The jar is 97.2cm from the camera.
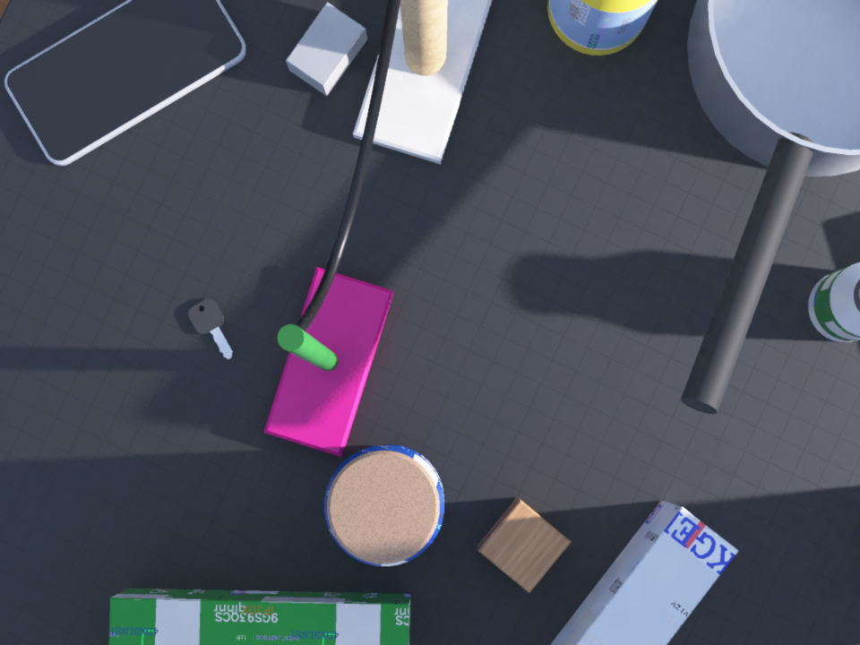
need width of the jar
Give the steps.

Depth ≈ 97.2 cm, as given
Edge pixels: (324, 505), (443, 505)
Apparent span = 443 - 324 = 119 px
Focal length ≈ 1600 px
Real span = depth × apparent span / focal length = 97.2 × 119 / 1600 = 7.2 cm
